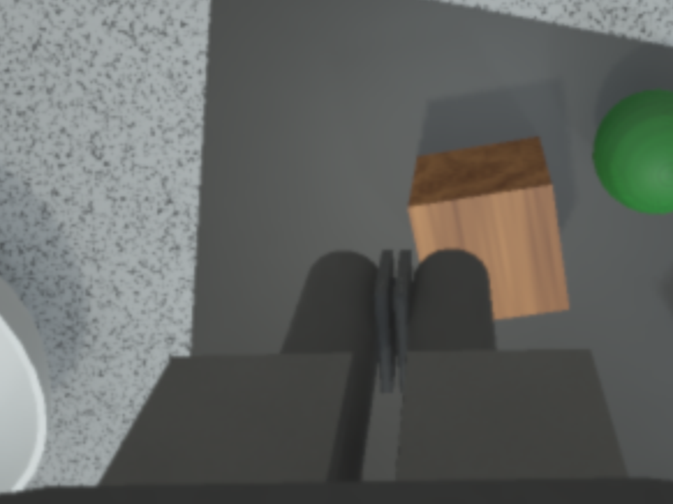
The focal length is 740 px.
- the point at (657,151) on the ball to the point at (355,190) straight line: 12 cm
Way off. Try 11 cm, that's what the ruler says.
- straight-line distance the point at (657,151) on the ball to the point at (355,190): 11 cm
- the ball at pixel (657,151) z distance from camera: 21 cm
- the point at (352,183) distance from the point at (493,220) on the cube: 7 cm
